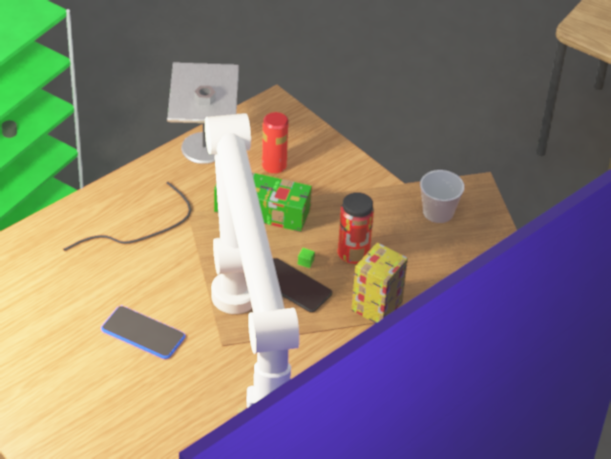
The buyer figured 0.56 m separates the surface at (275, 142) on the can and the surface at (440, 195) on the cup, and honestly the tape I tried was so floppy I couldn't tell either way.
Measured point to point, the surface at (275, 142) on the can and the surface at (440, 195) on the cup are 0.36 m apart.
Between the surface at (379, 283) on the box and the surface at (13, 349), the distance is 0.7 m.
